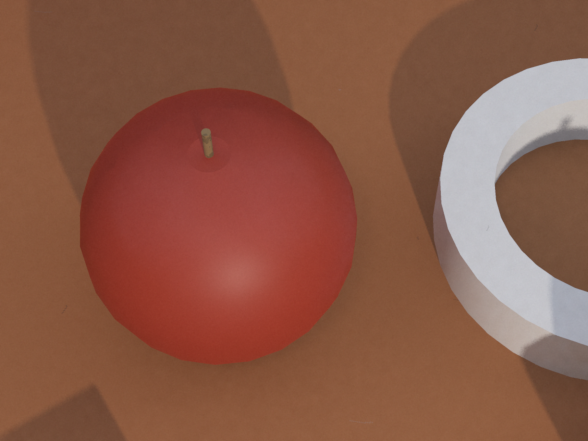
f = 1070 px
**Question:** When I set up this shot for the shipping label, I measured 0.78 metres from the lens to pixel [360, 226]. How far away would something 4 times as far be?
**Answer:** 3.12 metres.

